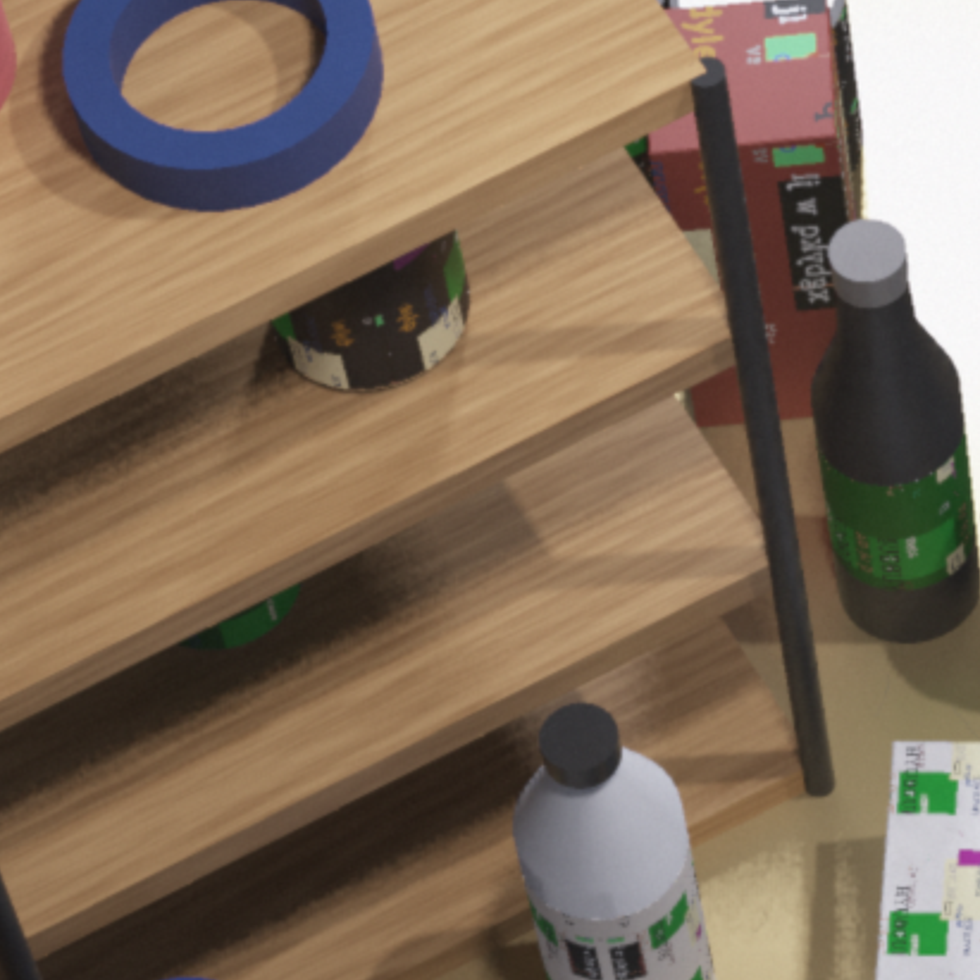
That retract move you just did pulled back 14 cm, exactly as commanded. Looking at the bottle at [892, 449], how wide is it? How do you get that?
Distance ≈ 237.6 cm
Edge pixels: (817, 439), (964, 422)
Size in the image = √((964 − 817)² + (439 − 422)²) = 148 px
Focal length ≈ 6040 px
Actual size = distance × size in the image ÷ focal length = 237.6 × 148 ÷ 6040 = 5.8 cm
